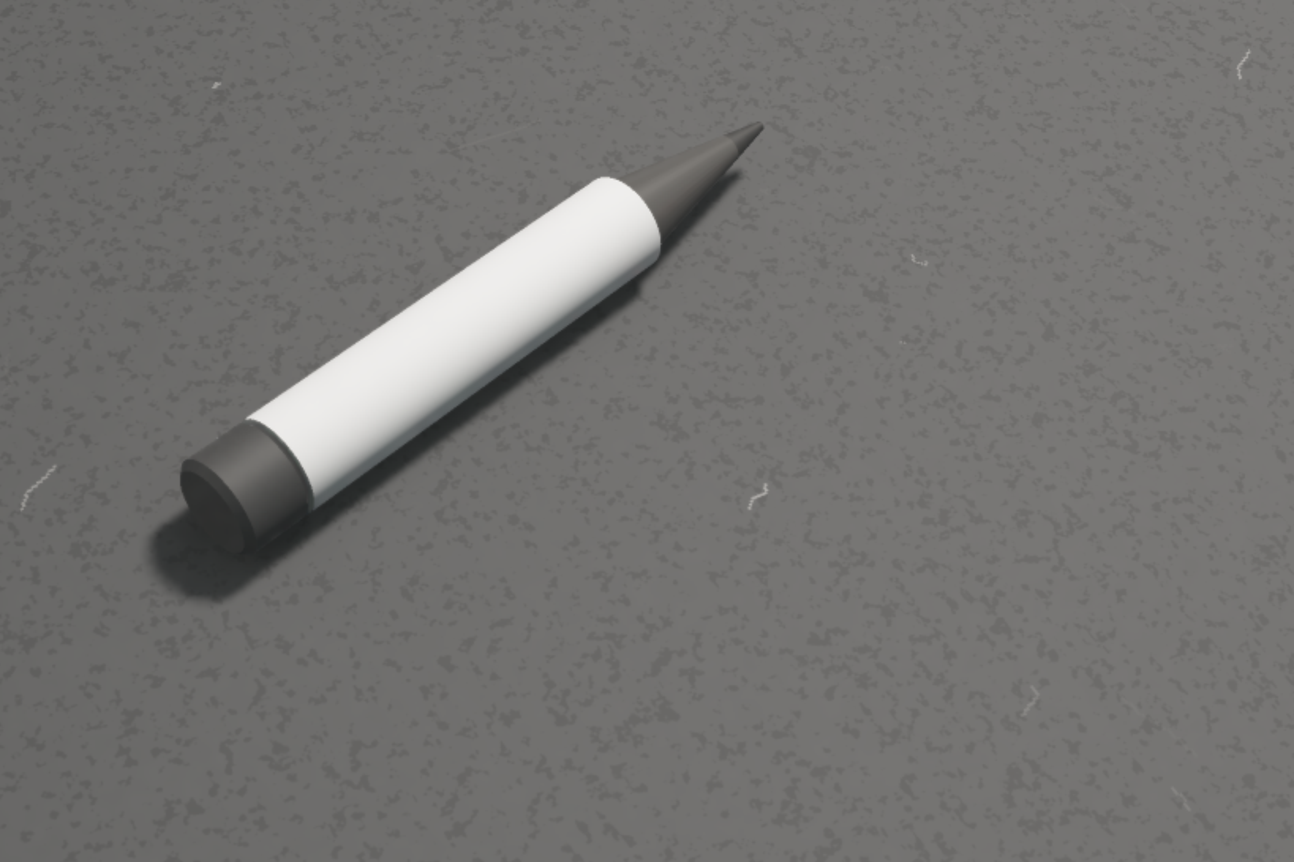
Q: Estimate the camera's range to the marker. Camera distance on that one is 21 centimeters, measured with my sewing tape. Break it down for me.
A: Distance ≈ 21.0 cm (from the question)
There's nothing to calculate: the depth is 21.0 cm.
